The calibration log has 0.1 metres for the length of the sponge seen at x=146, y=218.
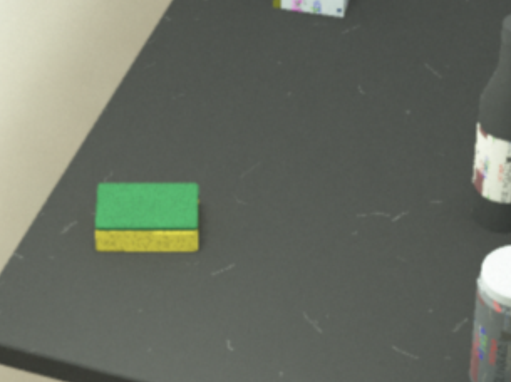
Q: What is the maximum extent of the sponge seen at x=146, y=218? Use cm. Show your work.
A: Physical size ~ 10.0 cm, as given
There's nothing to calculate: the length is 10.0 cm.
